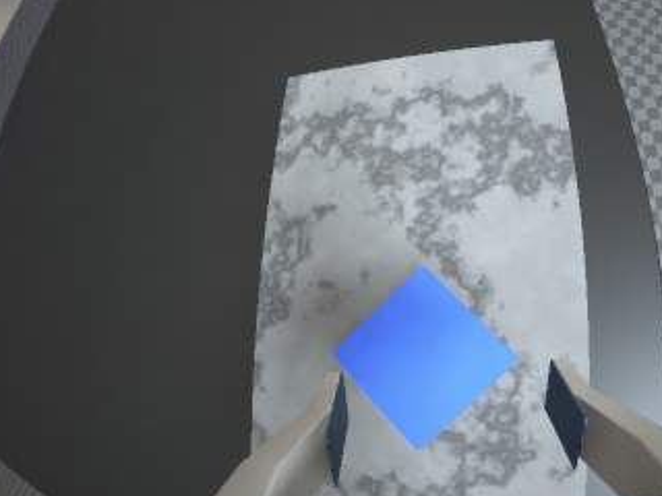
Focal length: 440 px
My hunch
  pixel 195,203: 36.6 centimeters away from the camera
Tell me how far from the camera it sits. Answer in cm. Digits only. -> 40.2
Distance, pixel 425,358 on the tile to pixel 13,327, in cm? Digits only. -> 58.6
